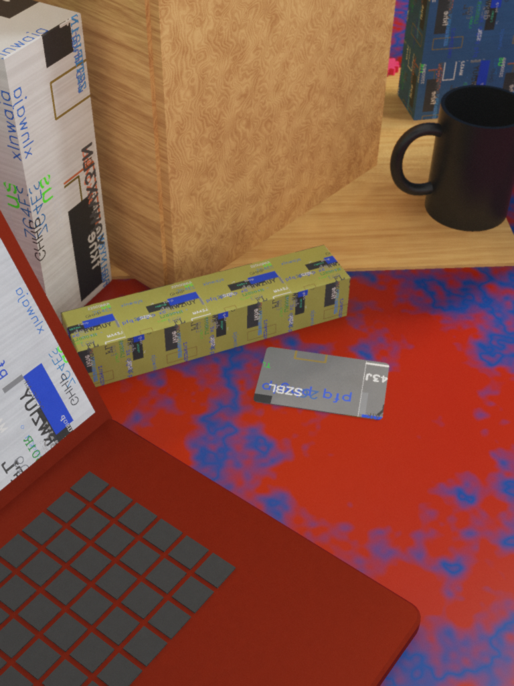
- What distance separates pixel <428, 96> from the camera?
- 0.881 metres
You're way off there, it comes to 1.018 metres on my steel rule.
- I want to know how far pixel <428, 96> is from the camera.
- 1.018 metres
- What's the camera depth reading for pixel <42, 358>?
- 0.654 metres
